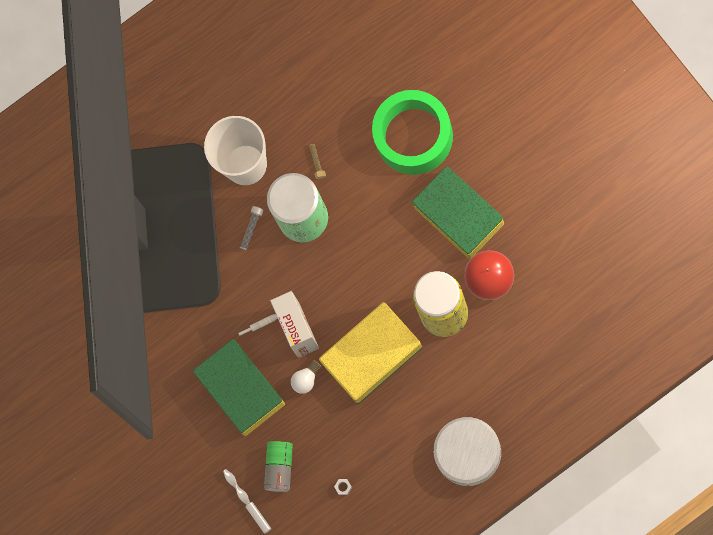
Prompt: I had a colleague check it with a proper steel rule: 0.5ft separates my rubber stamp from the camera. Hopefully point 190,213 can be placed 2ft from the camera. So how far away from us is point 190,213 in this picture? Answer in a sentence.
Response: It's 12.5ft away.

